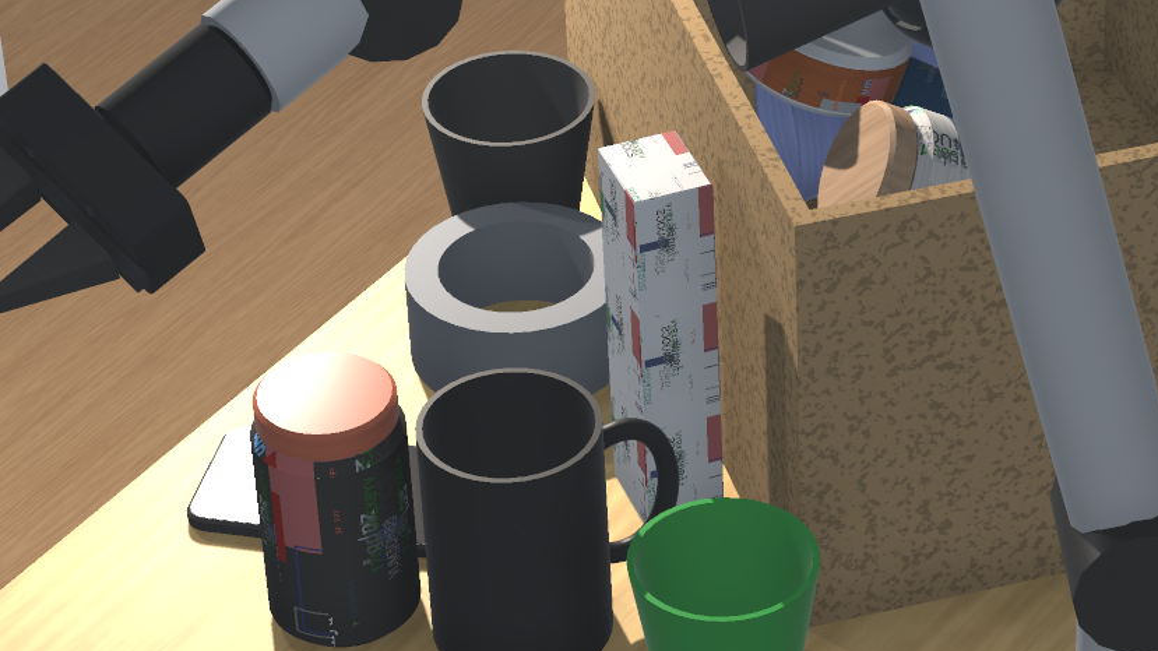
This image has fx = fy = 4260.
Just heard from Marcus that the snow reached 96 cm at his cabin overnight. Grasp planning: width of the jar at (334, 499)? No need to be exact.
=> 7 cm.
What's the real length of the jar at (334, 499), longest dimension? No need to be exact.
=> 13 cm.
